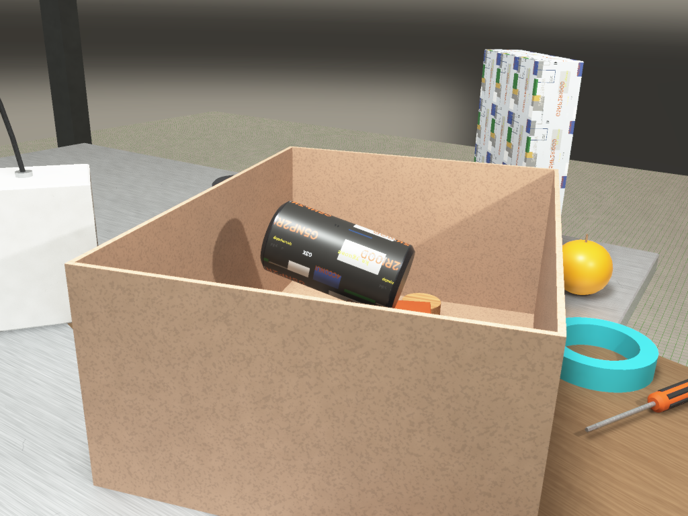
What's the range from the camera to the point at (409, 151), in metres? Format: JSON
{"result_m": 5.14}
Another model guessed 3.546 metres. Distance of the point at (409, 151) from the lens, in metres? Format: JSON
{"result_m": 5.14}
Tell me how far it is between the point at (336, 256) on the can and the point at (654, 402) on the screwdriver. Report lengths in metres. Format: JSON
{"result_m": 0.304}
